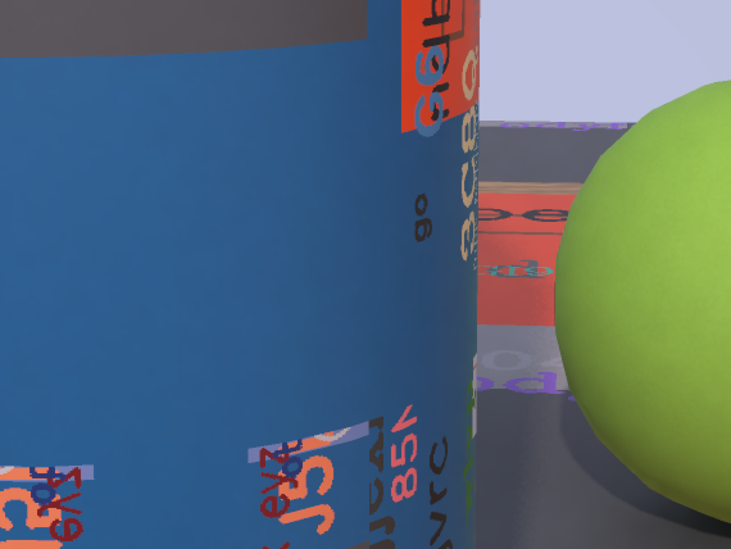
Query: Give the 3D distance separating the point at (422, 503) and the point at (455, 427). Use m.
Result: 0.009 m.
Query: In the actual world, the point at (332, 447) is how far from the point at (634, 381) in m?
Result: 0.149 m.
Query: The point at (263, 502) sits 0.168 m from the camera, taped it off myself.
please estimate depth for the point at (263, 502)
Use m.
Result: 0.168 m.
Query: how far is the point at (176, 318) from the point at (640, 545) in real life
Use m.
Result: 0.183 m.
